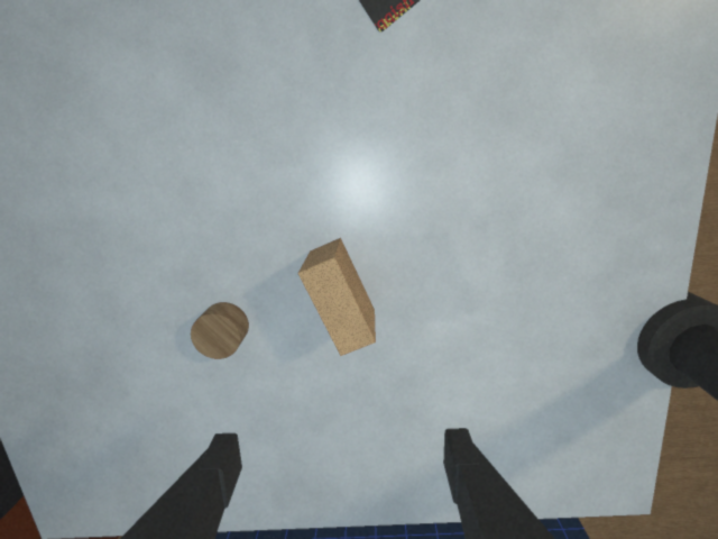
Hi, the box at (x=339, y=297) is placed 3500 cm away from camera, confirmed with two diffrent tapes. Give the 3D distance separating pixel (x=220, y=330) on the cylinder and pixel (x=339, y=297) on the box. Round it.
13 cm.
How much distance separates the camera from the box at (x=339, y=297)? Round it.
I think there's been a mix-up: it looks like 33 cm, not 3500 cm.
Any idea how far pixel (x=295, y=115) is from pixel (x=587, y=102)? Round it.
25 cm.
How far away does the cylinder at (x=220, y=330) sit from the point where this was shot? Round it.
39 cm.
